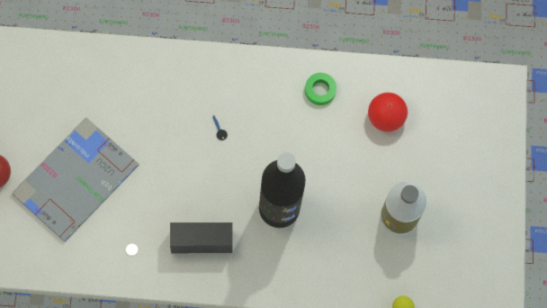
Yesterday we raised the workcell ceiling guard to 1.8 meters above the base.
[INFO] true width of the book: 0.14 meters
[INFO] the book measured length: 0.2 meters
